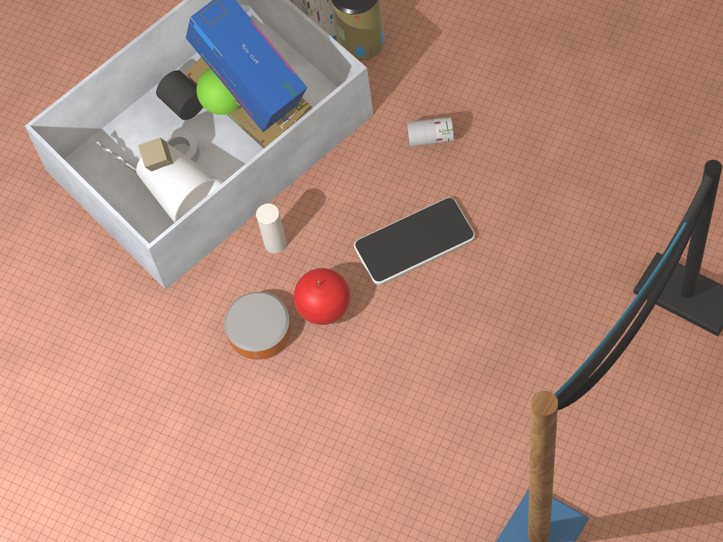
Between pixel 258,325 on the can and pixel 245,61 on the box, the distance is 34 centimeters.
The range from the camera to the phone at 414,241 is 232 centimeters.
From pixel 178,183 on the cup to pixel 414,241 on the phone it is 32 centimeters.
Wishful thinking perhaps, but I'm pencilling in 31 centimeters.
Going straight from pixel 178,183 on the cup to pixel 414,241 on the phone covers 32 centimeters.
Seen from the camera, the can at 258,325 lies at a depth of 225 centimeters.
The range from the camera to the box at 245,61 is 224 centimeters.
